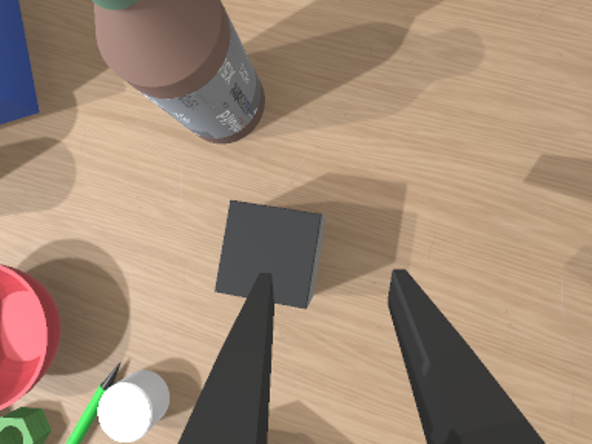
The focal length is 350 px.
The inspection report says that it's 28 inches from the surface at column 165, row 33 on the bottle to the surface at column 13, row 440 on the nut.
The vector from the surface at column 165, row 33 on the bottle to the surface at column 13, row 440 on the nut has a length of 28 inches.
